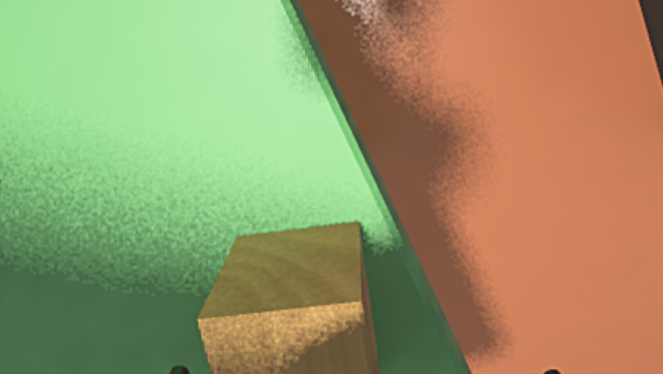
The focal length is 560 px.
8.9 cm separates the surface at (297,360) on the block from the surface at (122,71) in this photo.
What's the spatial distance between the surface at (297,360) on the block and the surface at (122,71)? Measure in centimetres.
8.9 cm
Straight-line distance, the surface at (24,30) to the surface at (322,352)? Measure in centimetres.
11.4 cm
